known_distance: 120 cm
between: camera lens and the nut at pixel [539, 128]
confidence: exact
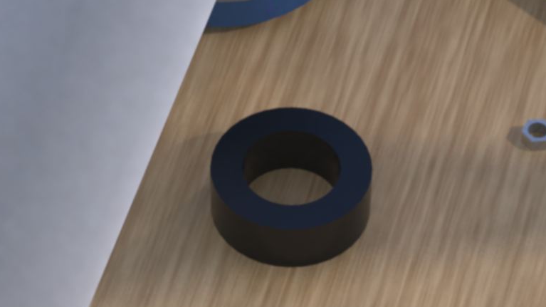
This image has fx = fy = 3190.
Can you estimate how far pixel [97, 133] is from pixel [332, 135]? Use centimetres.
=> about 40.7 cm
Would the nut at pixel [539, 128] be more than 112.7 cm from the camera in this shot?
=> yes
